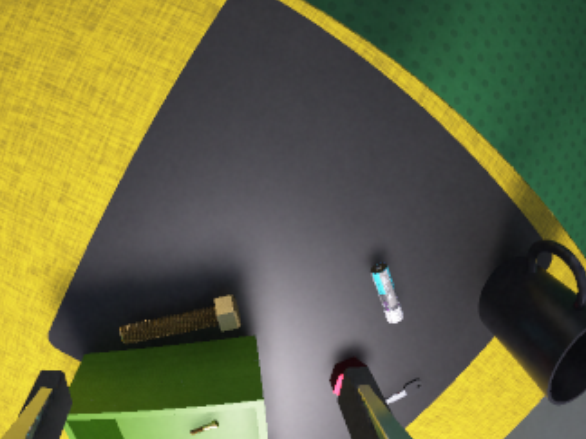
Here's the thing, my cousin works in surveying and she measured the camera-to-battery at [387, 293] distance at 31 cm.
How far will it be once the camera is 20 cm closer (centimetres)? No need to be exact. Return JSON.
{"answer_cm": 11}

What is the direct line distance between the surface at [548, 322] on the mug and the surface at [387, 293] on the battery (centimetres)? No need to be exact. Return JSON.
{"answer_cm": 13}

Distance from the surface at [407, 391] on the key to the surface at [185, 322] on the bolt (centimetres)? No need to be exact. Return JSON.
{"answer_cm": 23}

